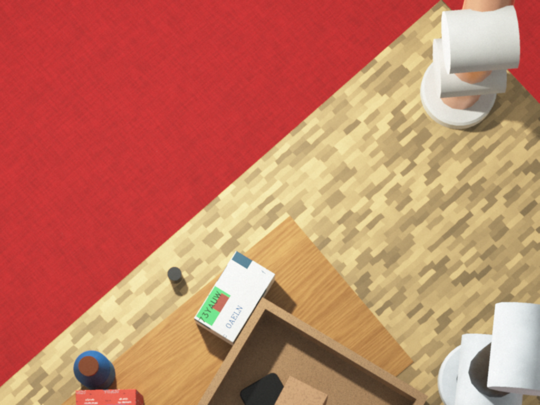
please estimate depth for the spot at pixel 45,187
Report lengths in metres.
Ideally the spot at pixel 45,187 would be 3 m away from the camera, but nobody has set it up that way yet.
3.8

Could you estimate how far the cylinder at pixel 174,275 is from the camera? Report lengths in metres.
3

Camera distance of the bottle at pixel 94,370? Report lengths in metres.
2.8

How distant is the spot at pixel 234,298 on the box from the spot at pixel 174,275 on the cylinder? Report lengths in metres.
0.1

